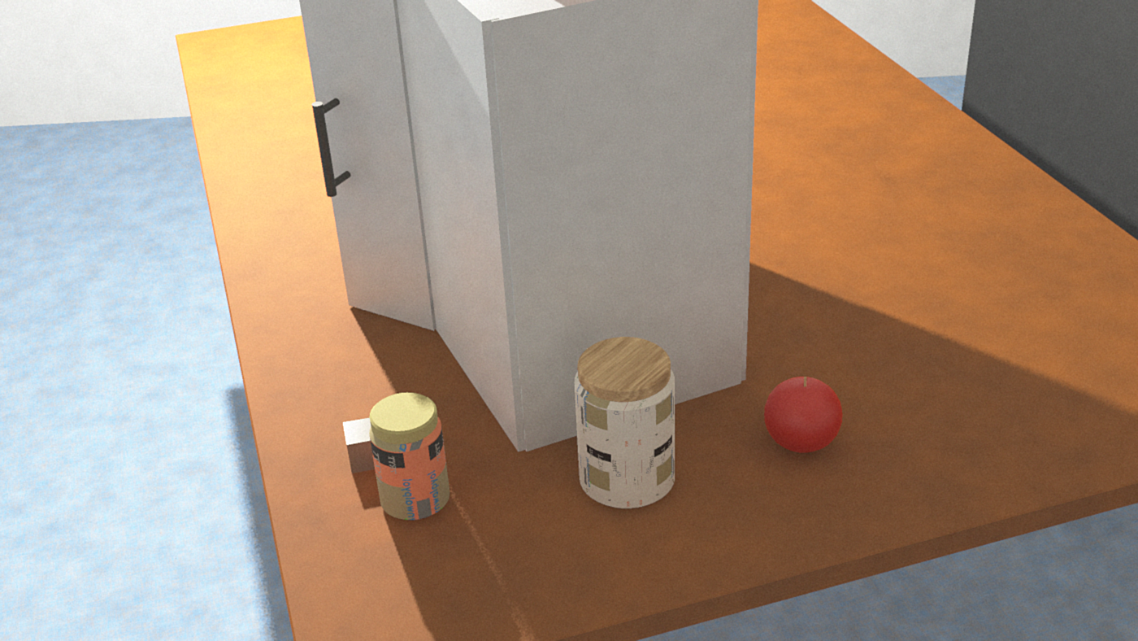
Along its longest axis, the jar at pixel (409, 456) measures 0.116 meters.
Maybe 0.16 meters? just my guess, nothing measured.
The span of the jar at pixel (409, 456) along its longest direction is 0.116 meters.
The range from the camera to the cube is 1.287 meters.
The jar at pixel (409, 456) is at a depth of 1.194 meters.
